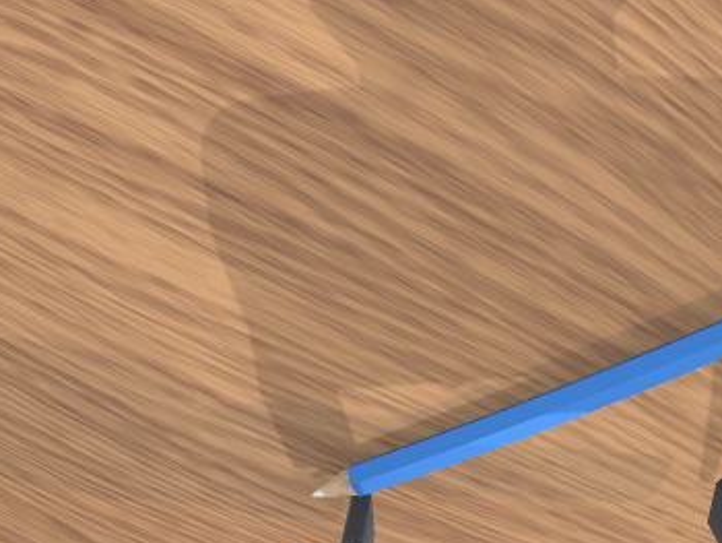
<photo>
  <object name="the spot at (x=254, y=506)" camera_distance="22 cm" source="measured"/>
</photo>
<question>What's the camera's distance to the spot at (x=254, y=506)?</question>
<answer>22 cm</answer>
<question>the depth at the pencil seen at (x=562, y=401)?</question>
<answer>18.2 cm</answer>
